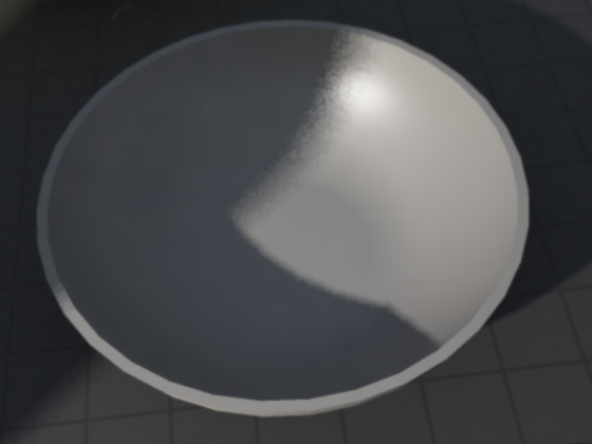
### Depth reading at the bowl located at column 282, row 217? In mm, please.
around 293 mm

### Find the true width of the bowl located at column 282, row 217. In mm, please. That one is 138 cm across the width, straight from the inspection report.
It looks closer to 138 mm, so I'd double-check that 138 cm.

